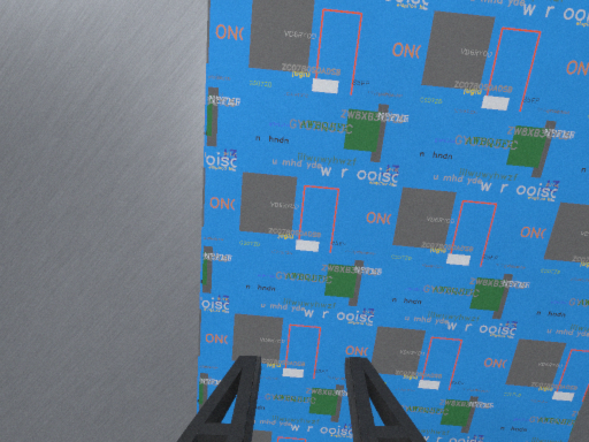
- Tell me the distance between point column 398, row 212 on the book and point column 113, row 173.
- 11 cm
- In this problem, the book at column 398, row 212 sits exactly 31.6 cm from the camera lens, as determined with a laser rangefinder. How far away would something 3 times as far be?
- 94.8 cm
